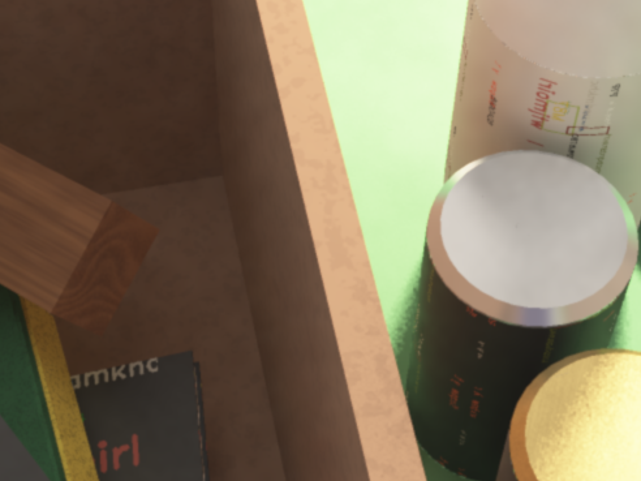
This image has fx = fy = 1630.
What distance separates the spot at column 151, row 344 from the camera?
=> 62.1 cm
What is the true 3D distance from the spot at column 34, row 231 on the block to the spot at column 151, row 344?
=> 10.3 cm
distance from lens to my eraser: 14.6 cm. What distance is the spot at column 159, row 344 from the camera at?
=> 62.1 cm
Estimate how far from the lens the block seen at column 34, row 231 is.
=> 53.2 cm
